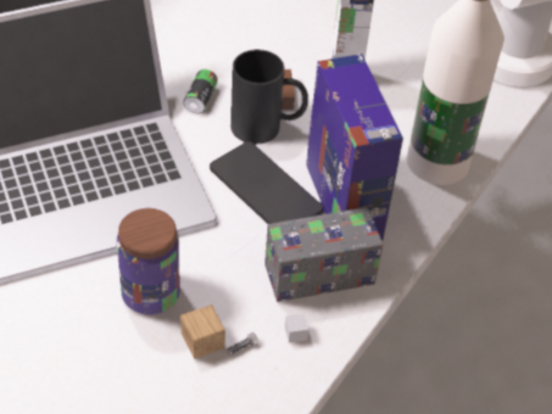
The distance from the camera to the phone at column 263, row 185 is 1.5 m.
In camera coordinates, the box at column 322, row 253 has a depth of 1.34 m.
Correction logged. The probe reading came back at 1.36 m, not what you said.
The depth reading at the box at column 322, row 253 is 1.36 m.
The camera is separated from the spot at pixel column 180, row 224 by 1.47 m.
